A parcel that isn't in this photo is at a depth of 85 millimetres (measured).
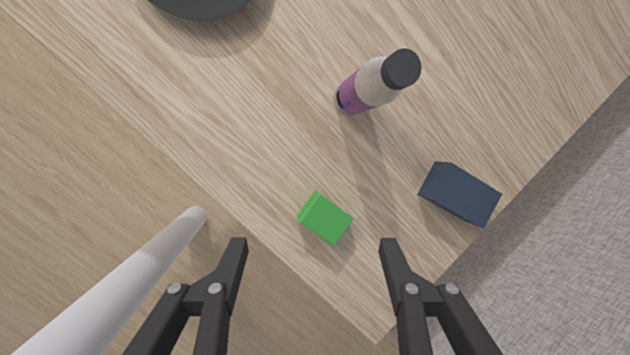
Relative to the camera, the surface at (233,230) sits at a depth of 1195 millimetres.
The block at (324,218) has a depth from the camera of 332 millimetres.
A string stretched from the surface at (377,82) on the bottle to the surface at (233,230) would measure 1091 millimetres.
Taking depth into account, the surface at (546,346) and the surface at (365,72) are 534 millimetres apart.
